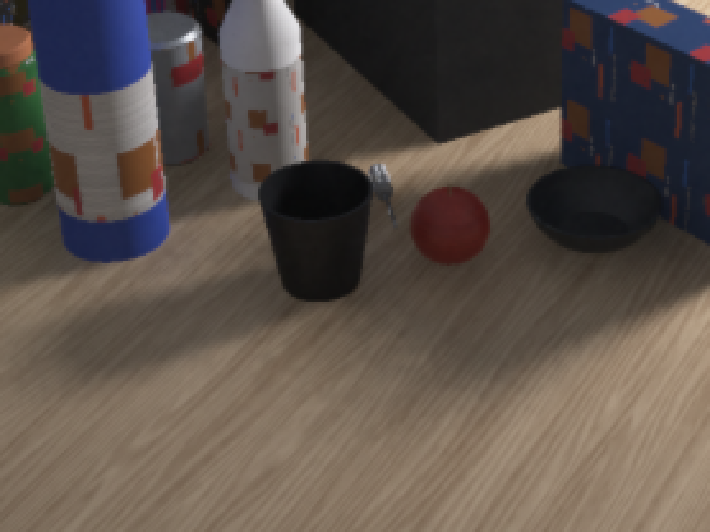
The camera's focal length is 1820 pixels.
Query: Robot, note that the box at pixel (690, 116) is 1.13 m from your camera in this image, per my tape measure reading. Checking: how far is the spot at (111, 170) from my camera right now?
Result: About 1.14 m.
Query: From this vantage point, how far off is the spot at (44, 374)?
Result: About 1.08 m.
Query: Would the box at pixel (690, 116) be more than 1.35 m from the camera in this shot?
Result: No.
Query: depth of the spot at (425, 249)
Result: About 1.14 m.
